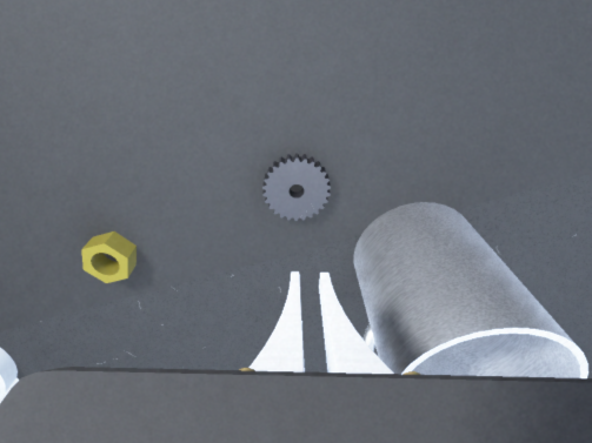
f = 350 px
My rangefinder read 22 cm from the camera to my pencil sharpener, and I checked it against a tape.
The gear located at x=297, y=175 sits 22.2 cm from the camera.
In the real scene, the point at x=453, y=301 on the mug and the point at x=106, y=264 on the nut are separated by 23.6 cm, point to point.
